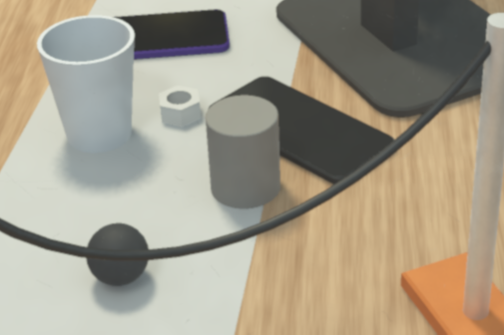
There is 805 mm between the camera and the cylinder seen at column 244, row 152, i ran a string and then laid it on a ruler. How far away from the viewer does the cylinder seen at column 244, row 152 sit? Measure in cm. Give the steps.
Distance = 80.5 cm (your figure)
Answer: 80.5 cm
